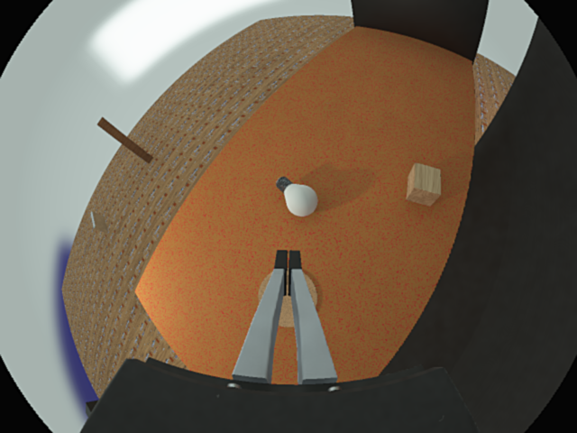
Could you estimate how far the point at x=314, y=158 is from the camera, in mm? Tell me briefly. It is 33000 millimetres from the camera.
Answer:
I think there's been a mix-up: it looks like 394 millimetres, not 33000 millimetres.
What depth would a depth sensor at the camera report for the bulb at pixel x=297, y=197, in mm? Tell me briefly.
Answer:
314 millimetres, roughly.
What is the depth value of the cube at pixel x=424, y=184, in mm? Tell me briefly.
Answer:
It's 267 millimetres away.
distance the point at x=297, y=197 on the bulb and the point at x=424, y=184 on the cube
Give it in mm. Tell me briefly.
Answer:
Around 211 millimetres.
